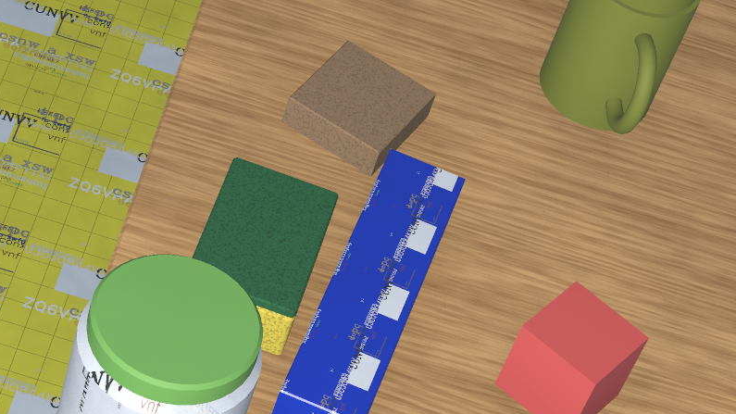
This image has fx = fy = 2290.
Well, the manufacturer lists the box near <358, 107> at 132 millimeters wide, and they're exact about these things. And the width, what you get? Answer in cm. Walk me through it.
Real size = 13.2 cm (from the question)
So the width is 13.2 cm.
